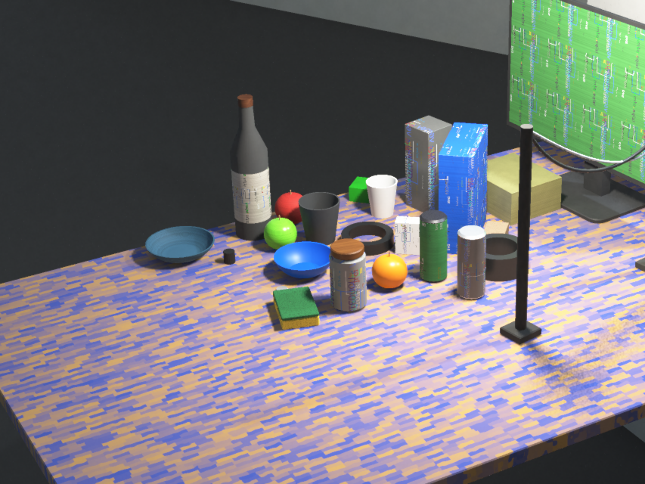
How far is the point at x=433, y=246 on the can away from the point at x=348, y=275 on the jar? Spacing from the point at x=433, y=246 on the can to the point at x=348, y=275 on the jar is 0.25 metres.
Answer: 0.25 metres.
